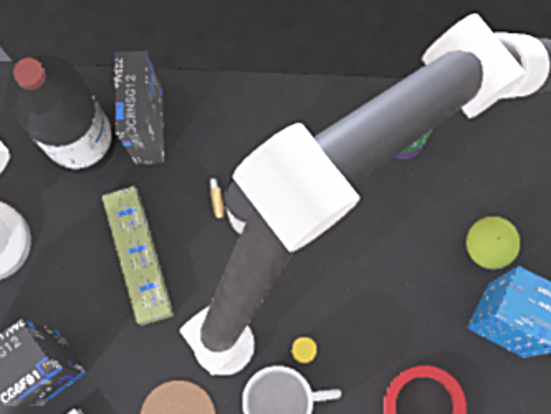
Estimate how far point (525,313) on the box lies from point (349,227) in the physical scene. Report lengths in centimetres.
29.2 cm
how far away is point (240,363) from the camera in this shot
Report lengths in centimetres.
135.7 cm
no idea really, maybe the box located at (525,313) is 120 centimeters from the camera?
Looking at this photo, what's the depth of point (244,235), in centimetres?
81.3 cm
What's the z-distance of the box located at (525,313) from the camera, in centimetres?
121.2 cm
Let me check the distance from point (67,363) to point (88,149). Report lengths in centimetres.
26 cm
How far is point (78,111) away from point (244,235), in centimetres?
46.6 cm
